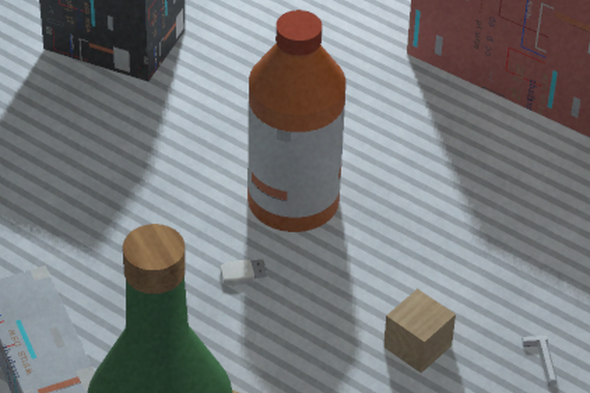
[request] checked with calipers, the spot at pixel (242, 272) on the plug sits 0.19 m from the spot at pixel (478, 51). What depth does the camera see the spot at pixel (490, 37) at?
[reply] 1.03 m from the camera.
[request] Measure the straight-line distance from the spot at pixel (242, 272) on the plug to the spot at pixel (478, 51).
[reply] The answer is 0.19 m.
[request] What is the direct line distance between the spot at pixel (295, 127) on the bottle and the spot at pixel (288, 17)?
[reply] Straight line: 0.05 m.
